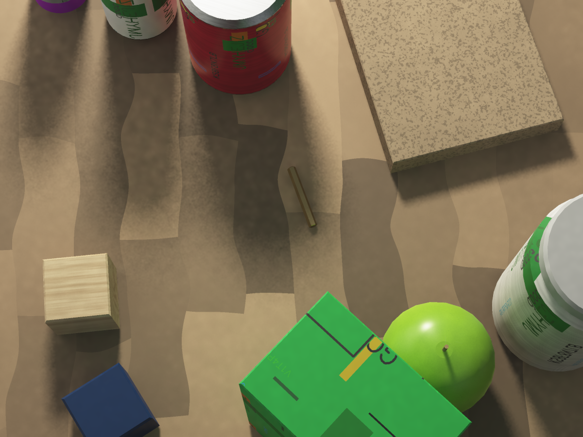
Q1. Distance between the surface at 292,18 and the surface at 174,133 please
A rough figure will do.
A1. Approximately 13 cm.

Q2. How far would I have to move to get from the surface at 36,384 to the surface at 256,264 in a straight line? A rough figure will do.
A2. Approximately 17 cm.

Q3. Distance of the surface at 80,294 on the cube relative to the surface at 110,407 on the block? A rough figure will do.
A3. Approximately 8 cm.

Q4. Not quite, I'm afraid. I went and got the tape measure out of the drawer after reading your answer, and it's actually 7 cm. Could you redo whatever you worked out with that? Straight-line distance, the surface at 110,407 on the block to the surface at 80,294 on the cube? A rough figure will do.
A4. 7 cm.

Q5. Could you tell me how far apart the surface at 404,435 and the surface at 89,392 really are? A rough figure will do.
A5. Approximately 21 cm.

